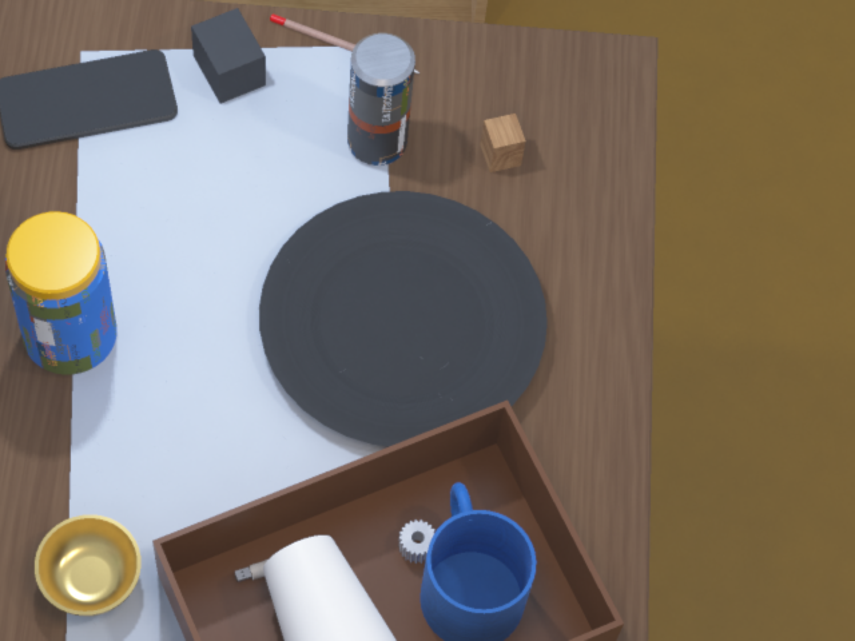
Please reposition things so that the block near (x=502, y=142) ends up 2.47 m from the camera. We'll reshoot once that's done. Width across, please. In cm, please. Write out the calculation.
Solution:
Distance from the camera: about 177.9 cm
Edge pixels: (482, 147), (523, 138)
Size in pixels = sqrt((523 - 482)^2 + (147 - 138)^2) = 42 px
Focal length: about 2060 px
Actual size = distance from the camera * size in pixels / focal length = 177.9 * 42 / 2060 = 3.6 cm
